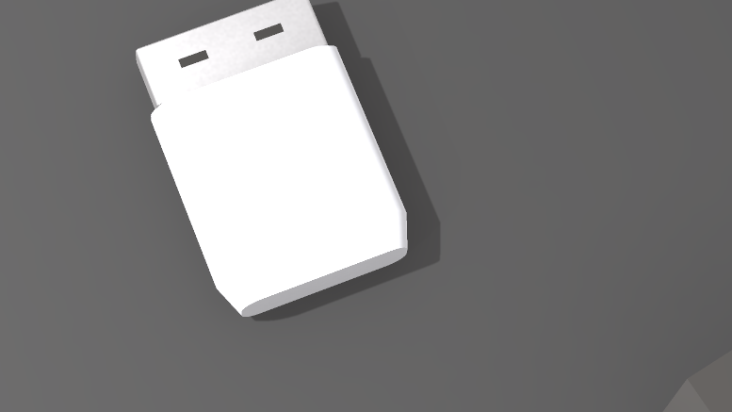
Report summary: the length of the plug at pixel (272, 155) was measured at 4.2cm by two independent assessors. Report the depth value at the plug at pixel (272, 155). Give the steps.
Actual size = 4.2 cm (from the question)
Endpoints: (221, 19), (326, 288)
Size in pixels = √((326 - 221)² + (288 - 19)²) = 289 px
Focal length ≈ 2480 px
Depth = focal length · actual size / size in pixels = 2480 · 4.2 / 289 = 36.0 cm
